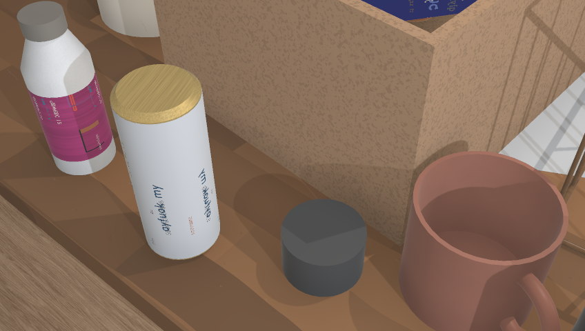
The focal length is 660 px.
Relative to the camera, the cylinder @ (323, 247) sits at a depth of 16.7 in.
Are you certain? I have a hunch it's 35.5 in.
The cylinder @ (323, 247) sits 16.7 in from the camera.
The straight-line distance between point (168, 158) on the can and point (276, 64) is 4.5 in.
